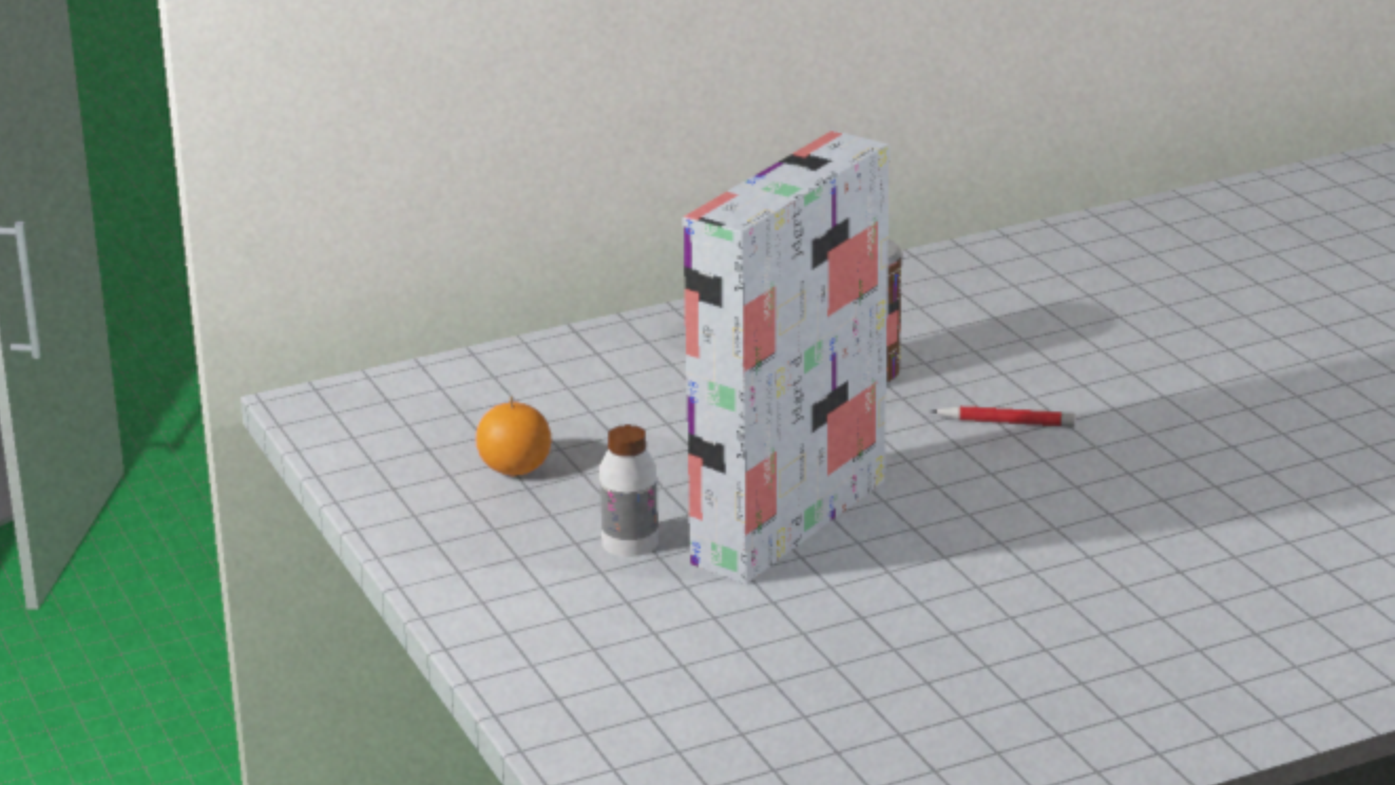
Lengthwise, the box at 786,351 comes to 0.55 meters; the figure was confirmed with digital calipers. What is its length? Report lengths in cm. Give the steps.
Physical size ≈ 55.0 cm, as given
There's nothing to calculate: the length is 55.0 cm.
